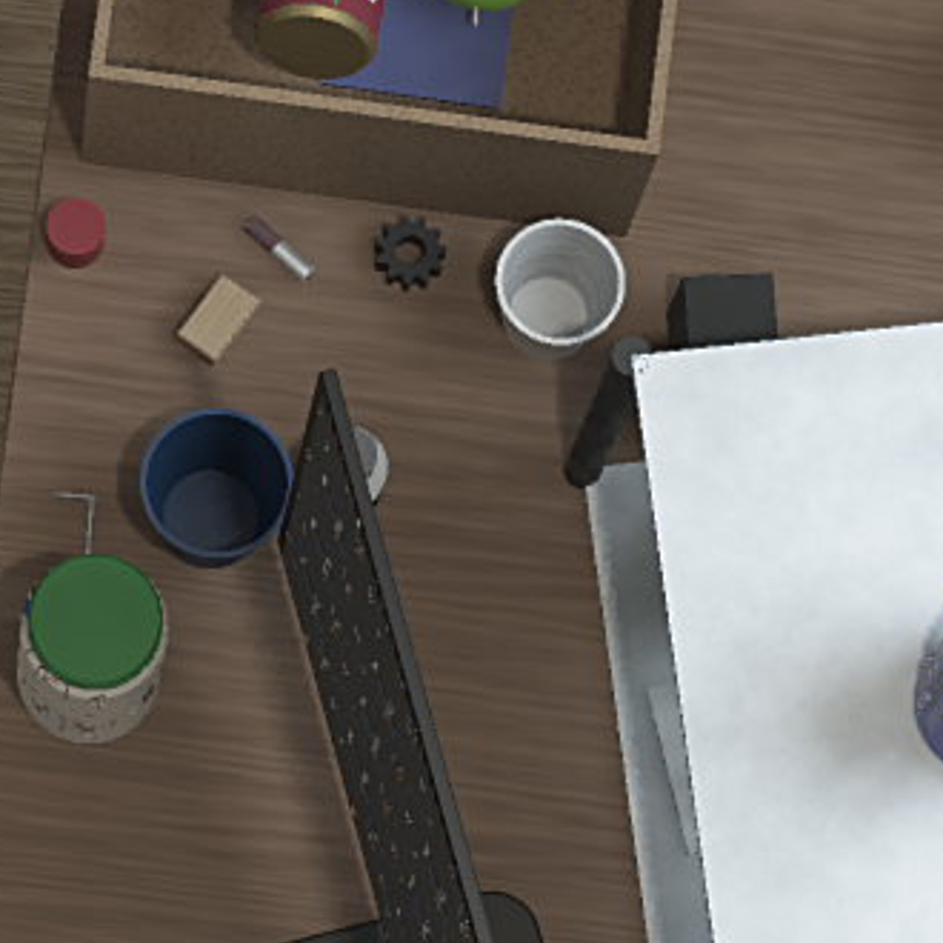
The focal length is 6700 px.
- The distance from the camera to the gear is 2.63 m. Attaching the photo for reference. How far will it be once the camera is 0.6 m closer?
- 2.03 m
